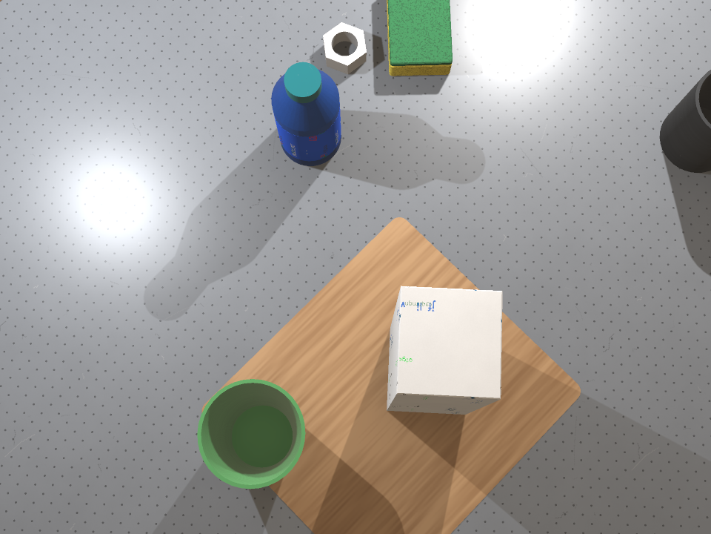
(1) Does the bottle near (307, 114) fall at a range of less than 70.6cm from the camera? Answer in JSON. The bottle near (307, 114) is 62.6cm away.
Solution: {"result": true}
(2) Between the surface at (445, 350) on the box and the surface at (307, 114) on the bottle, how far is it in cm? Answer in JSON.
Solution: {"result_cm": 20.5}
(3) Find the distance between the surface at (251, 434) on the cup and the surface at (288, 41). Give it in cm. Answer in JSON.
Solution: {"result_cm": 30.6}
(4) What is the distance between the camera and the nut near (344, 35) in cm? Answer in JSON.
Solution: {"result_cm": 72.3}
